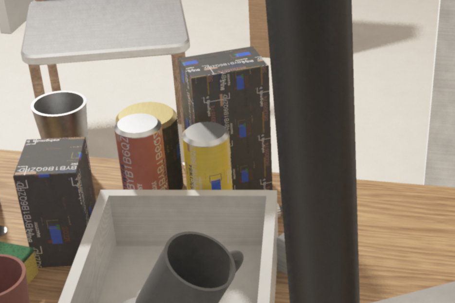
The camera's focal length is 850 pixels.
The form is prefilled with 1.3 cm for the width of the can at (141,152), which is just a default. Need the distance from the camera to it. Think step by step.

Real size ~ 5.2 cm
Edges: (118, 155), (164, 150)
Size in pixels = sqrt((164 - 118)**2 + (155 - 150)**2) = 46 px
Depth = focal length * real size / size in pixels = 850 * 5.2 / 46 = 96.1 cm
